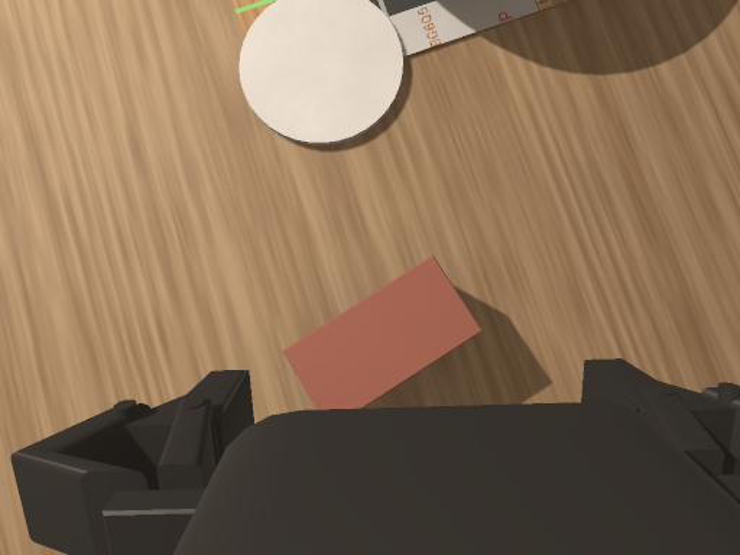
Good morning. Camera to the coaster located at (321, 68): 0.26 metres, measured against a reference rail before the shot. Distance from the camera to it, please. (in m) 0.26 metres
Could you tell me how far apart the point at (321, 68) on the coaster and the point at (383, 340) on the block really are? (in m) Around 0.153 metres
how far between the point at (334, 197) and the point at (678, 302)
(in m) Around 0.187 metres
